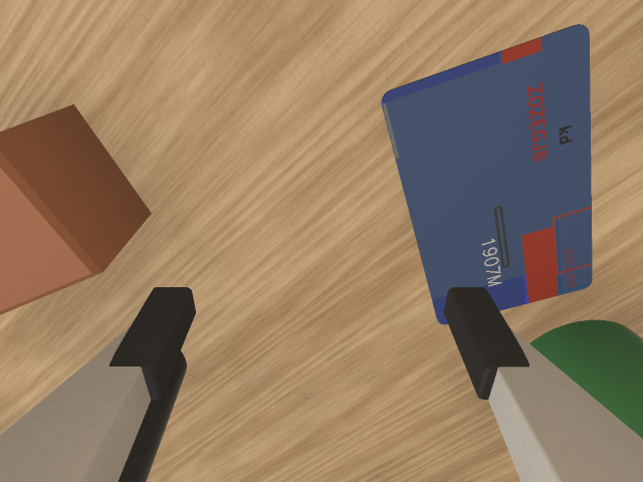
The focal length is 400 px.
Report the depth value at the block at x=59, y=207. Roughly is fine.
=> 4 inches
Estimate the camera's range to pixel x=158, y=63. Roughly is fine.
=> 4 inches
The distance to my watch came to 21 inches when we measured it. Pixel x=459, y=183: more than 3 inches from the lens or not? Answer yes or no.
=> yes
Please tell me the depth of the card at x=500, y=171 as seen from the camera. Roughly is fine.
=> 5 inches
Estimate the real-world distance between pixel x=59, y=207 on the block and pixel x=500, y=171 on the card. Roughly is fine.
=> 5 inches
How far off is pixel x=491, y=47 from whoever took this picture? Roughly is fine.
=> 4 inches
